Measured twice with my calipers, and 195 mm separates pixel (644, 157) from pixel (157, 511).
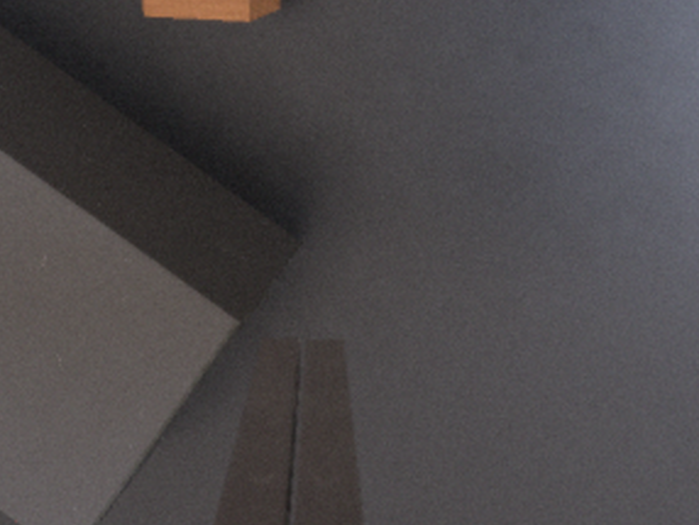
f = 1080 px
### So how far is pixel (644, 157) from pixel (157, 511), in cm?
The distance from pixel (644, 157) to pixel (157, 511) is 19.5 cm.

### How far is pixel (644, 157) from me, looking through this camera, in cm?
Pixel (644, 157) sits 29.2 cm from the camera.

